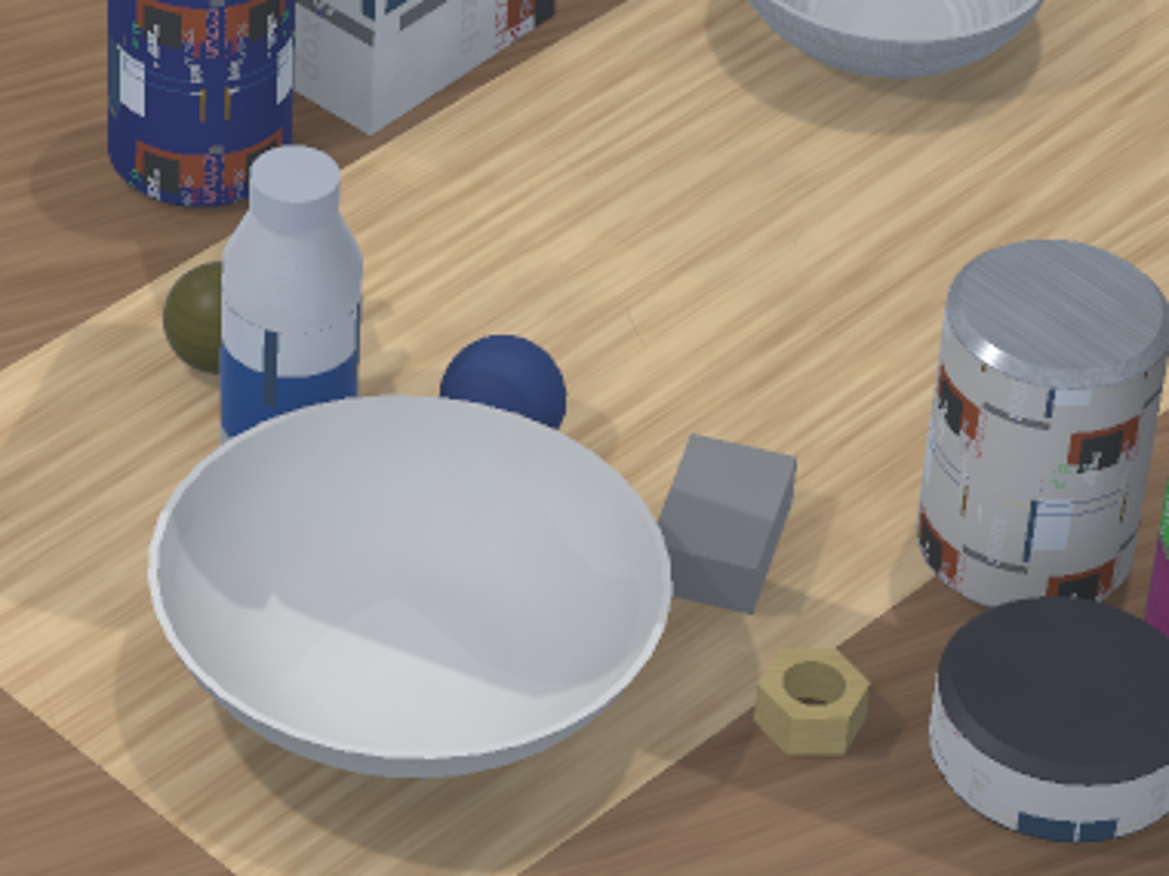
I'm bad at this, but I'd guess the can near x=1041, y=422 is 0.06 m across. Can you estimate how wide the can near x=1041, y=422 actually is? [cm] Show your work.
Depth ≈ 166.5 cm
Endpoints: (934, 411), (1150, 440)
Size in pixels = sqrt((1150 - 934)^2 + (440 - 411)^2) = 218 px
Focal length ≈ 5050 px
Actual size = depth * size in pixels / focal length = 166.5 * 218 / 5050 = 7.2 cm
